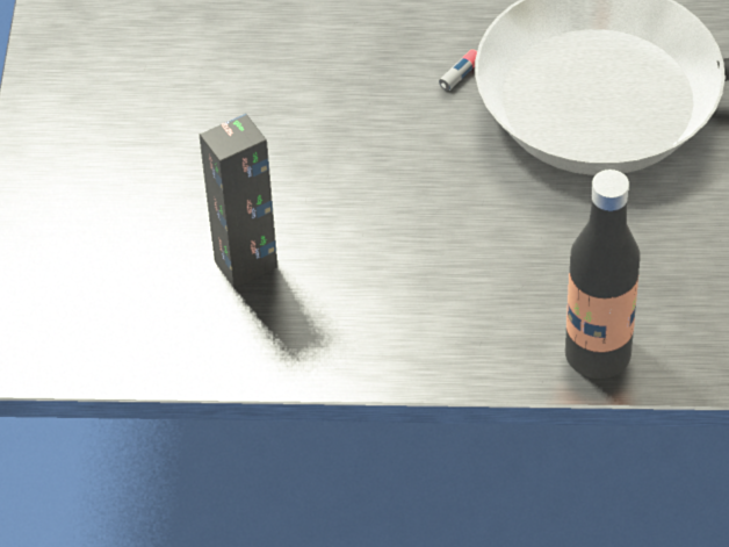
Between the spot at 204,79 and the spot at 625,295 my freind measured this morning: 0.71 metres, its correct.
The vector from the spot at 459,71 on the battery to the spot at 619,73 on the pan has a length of 0.21 metres.
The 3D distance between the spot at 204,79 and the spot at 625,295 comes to 0.71 metres.
